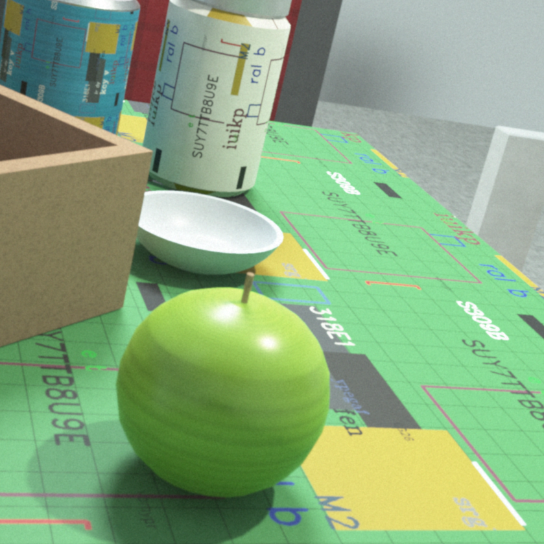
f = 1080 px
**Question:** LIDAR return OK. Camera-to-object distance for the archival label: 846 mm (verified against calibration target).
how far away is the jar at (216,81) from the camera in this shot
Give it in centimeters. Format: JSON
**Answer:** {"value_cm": 63.4}

